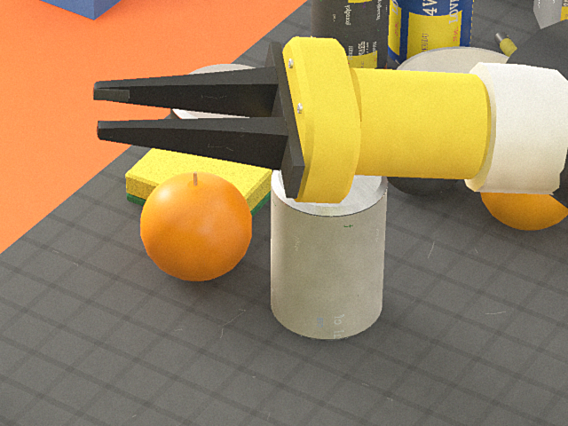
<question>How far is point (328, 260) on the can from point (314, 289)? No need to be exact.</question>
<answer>Approx. 0.03 m.</answer>
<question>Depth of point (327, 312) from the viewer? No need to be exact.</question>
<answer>Approx. 1.41 m.</answer>
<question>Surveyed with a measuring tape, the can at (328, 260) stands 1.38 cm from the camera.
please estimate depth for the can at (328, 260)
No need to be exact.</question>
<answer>I think there's been a mix-up: it looks like 1.38 m, not 1.38 cm.</answer>
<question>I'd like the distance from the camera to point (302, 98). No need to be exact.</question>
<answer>Approx. 1.09 m.</answer>
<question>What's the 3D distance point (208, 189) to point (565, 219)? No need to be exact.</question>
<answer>Approx. 0.26 m.</answer>
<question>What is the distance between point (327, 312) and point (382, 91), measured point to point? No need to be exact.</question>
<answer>Approx. 0.33 m.</answer>
